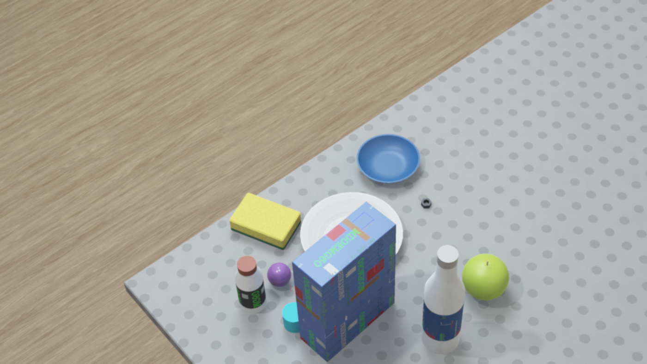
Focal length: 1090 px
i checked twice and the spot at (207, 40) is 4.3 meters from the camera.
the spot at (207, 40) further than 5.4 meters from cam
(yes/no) No
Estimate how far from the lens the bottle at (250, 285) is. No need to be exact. About 2.3 meters
